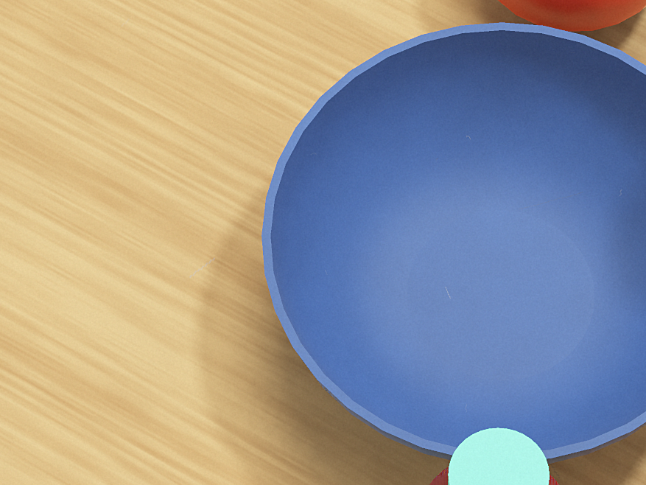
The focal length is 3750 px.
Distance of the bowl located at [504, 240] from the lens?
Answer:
1.3 m.
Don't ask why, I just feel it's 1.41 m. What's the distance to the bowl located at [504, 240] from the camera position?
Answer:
1.3 m.
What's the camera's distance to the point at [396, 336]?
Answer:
1.28 m.
